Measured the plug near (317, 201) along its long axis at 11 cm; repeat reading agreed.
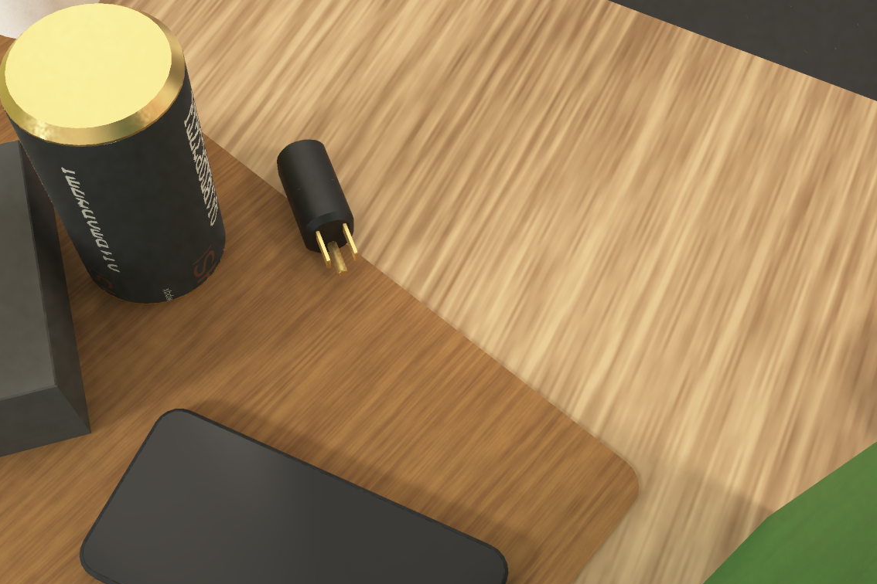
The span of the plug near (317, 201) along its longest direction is 11 cm.
